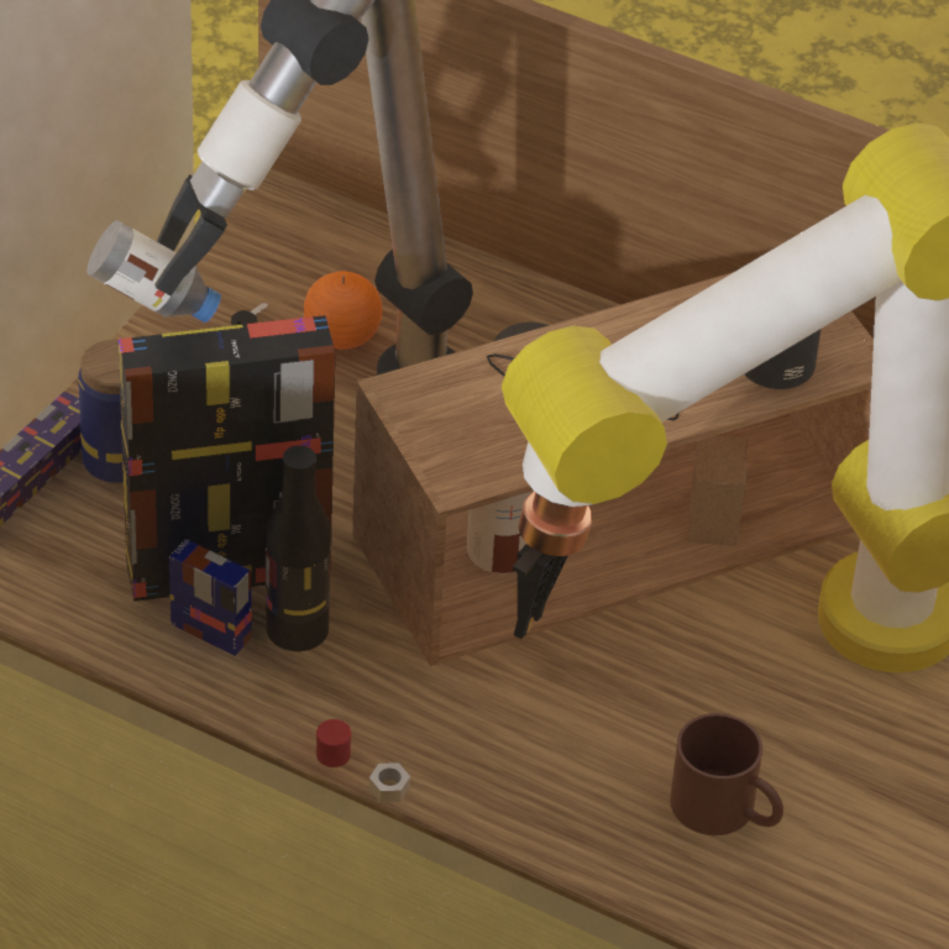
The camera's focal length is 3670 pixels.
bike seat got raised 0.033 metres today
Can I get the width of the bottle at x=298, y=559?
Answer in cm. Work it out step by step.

Depth ≈ 337.4 cm
Endpoints: (266, 548), (330, 548)
Apparent span = 330 − 266 = 64 px
Real span = depth × apparent span ÷ focal length = 337.4 × 64 ÷ 3670 = 5.9 cm
